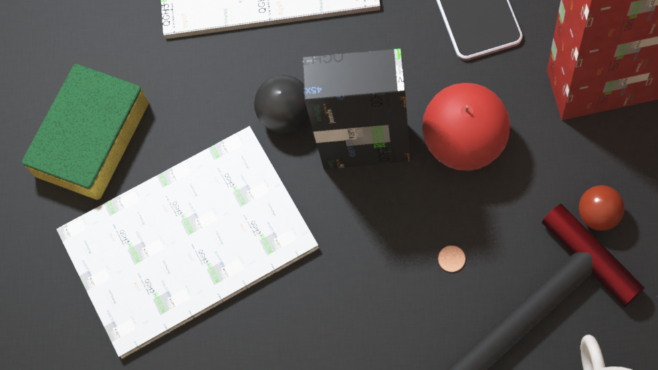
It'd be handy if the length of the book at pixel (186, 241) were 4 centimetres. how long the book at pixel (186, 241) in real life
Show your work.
Distance ≈ 110.2 cm
Edge pixels: (88, 294), (283, 185)
Size in the image = √((283 − 88)² + (294 − 185)²) = 223 px
Focal length ≈ 1160 px
Physical size = distance × size in the image ÷ focal length = 110.2 × 223 ÷ 1160 = 21.2 cm
